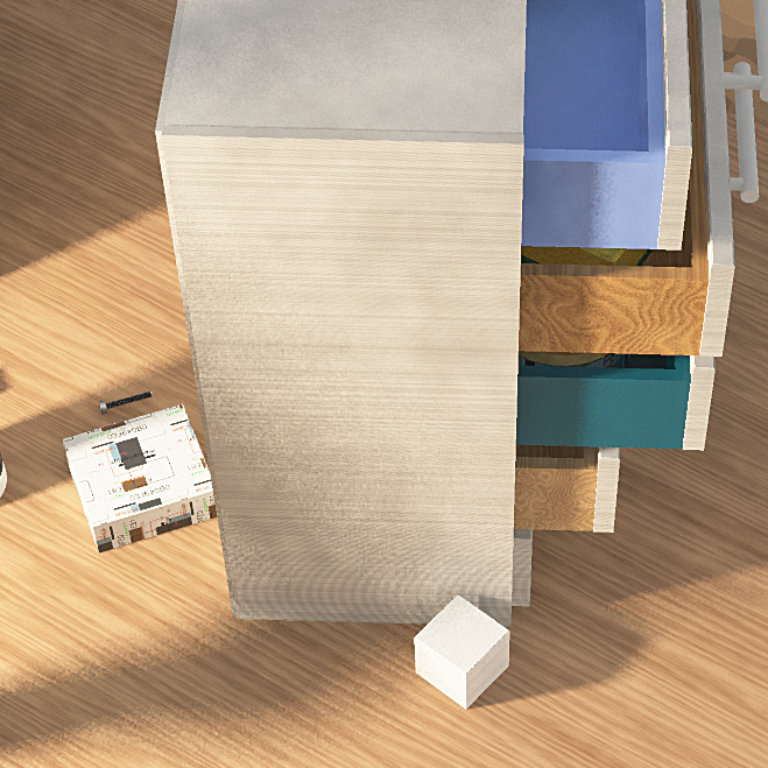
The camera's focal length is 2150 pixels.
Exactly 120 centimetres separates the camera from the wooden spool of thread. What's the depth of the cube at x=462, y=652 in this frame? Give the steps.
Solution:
Physical size ≈ 5.5 cm
Endpoints: (431, 682), (493, 619)
Apparent size = sqrt((493 - 431)^2 + (682 - 619)^2) = 88 px
Depth = focal length * physical size / apparent size = 2150 * 5.5 / 88 = 134.4 cm
